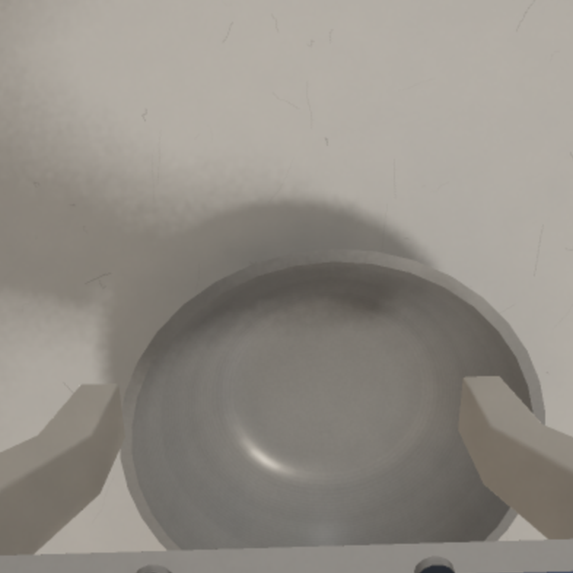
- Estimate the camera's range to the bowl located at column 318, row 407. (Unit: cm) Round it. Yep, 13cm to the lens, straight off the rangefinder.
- Measured from the camera, the bowl located at column 318, row 407 is 13cm away.
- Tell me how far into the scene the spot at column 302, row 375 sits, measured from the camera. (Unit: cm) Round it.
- The camera is separated from the spot at column 302, row 375 by 13cm.
